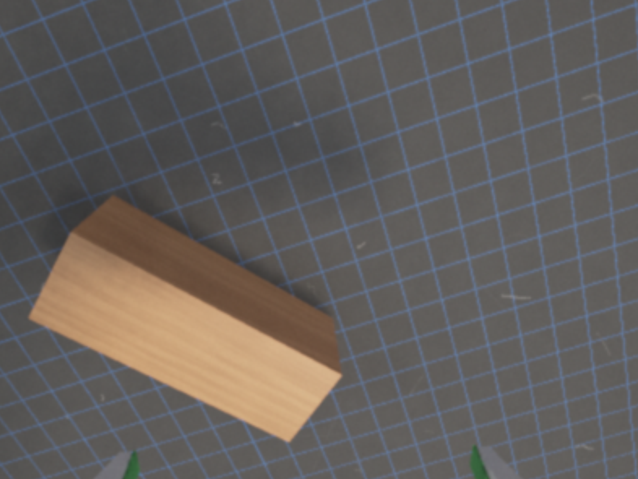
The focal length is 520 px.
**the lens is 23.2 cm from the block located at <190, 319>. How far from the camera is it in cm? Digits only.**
23.2

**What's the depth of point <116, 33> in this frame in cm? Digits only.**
24.4

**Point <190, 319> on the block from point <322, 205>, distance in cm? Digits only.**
9.1

